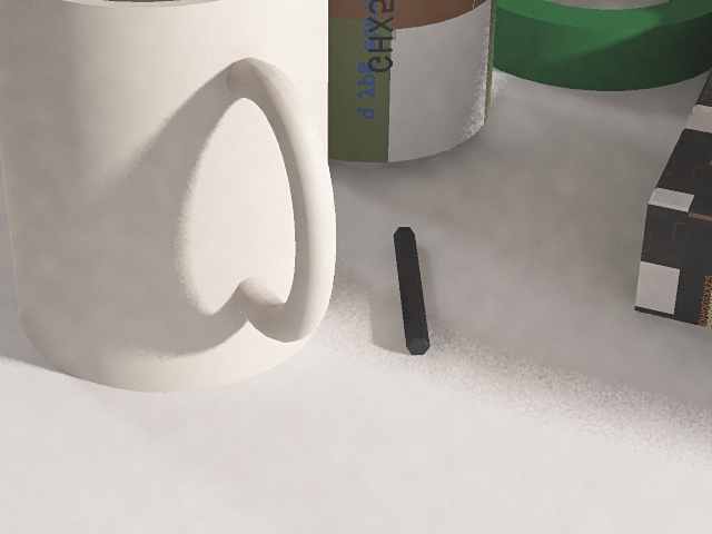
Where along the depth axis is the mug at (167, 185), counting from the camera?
Roughly 43.6 cm.
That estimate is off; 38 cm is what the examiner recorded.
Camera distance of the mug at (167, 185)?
38 cm.
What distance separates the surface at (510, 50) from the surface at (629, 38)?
Roughly 3.7 cm.
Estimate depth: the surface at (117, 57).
Roughly 36.2 cm.
